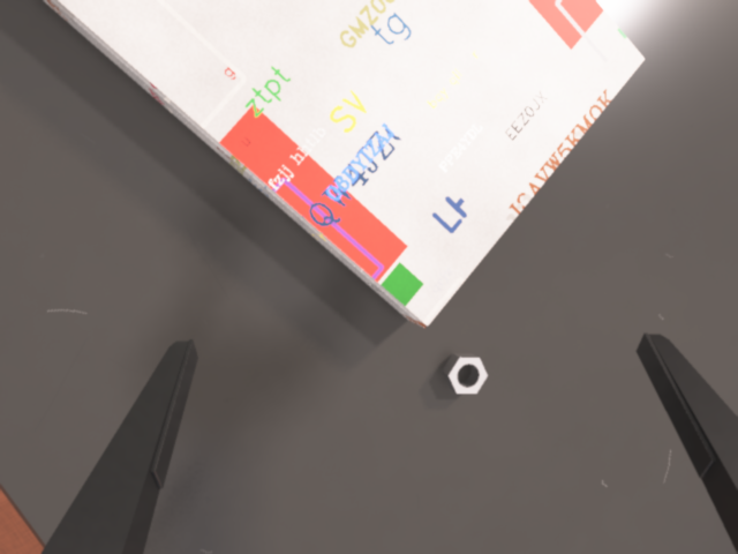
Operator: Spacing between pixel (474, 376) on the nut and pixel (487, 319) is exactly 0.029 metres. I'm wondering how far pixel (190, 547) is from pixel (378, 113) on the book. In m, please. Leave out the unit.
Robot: 0.207
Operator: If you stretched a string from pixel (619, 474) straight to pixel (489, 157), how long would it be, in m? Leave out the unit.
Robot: 0.19
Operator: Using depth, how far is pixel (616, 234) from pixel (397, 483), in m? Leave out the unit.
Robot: 0.169
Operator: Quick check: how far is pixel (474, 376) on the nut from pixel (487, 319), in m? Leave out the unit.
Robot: 0.029
